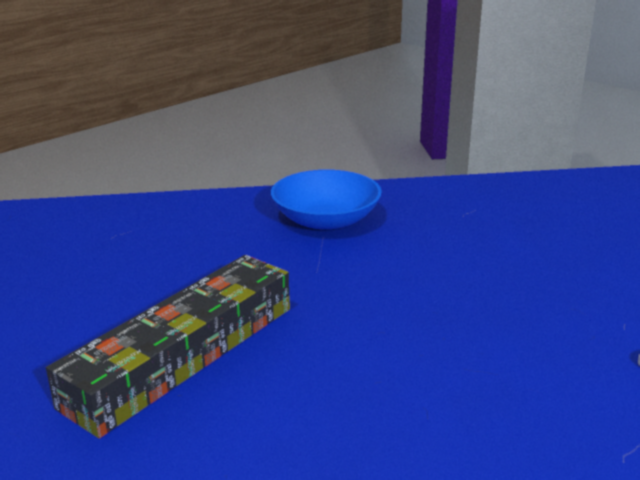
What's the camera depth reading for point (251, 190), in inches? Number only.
32.3
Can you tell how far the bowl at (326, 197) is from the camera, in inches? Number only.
30.9
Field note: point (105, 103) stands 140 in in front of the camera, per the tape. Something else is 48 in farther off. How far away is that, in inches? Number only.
188
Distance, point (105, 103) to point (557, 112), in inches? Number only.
90
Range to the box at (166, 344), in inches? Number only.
20.6
